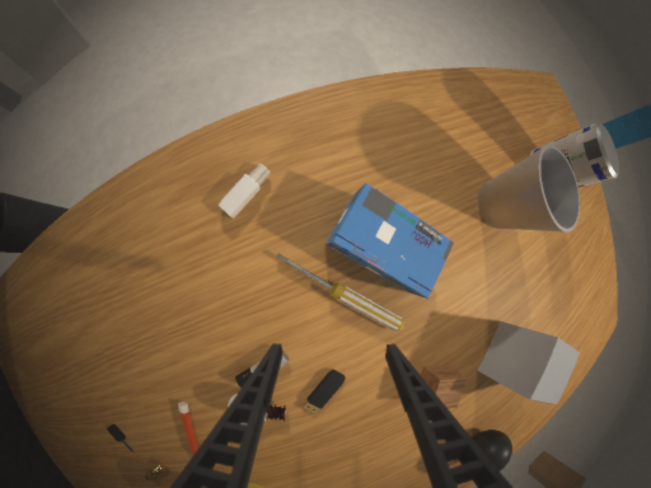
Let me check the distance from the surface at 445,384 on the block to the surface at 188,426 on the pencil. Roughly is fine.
My estimate is 25 centimeters.
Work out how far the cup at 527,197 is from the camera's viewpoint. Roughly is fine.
The depth is 16 centimeters.
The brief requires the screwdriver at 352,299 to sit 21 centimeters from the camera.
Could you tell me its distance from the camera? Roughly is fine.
20 centimeters.
